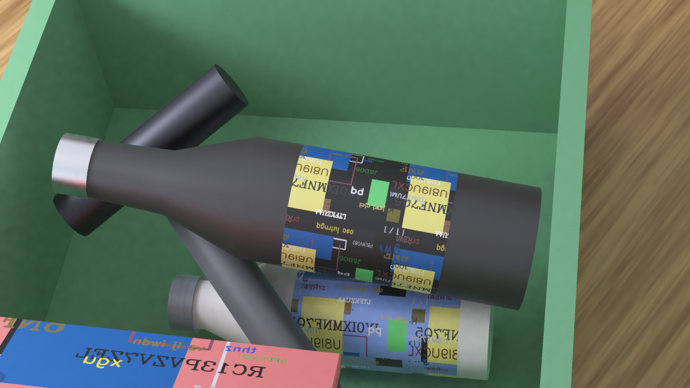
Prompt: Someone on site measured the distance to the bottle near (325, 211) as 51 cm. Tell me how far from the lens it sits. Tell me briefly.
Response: The depth is 51 cm.

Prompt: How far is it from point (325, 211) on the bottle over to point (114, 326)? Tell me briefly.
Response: Straight line: 15.1 cm.

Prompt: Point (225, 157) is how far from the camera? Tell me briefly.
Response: 52.1 cm from the camera.

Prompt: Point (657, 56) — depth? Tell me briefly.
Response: The camera is 68.3 cm from point (657, 56).

